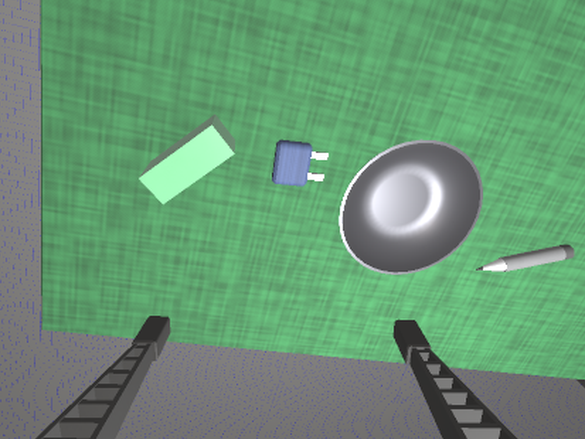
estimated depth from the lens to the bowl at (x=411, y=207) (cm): 39.5
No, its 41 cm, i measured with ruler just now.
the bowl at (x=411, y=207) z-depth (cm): 41
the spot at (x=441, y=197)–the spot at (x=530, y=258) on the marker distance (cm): 15.3
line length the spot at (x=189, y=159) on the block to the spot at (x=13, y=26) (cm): 84
